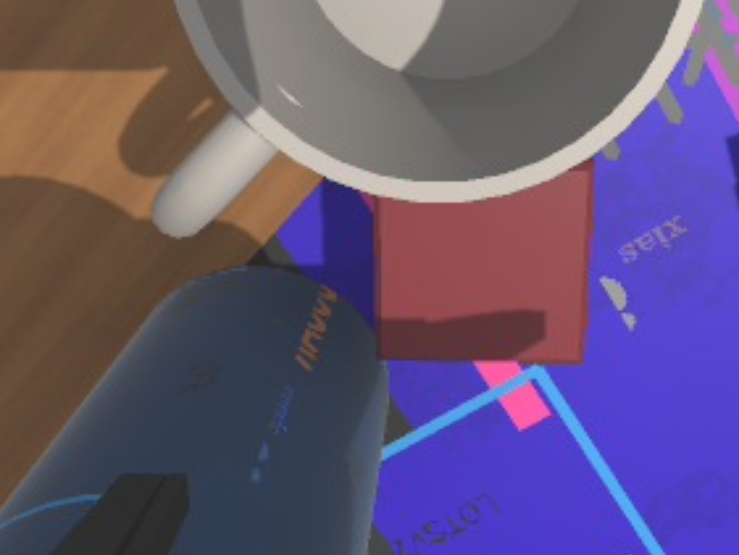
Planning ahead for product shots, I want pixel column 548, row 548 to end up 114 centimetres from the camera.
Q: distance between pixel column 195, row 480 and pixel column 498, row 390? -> Looks like 11.4 centimetres.
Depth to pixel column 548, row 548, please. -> 26.6 centimetres from the camera.
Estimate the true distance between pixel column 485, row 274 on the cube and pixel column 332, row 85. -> Roughly 5 centimetres in a straight line.
